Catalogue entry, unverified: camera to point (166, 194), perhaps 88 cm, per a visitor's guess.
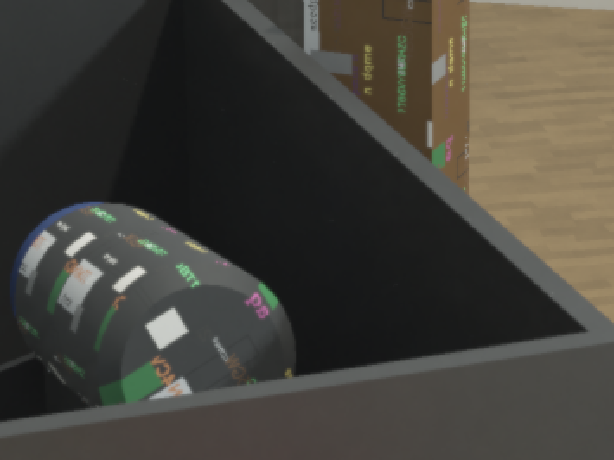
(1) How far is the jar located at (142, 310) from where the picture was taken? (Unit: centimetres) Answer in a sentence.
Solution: It's 91.4 cm away.
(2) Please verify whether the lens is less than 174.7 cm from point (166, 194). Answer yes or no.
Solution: yes
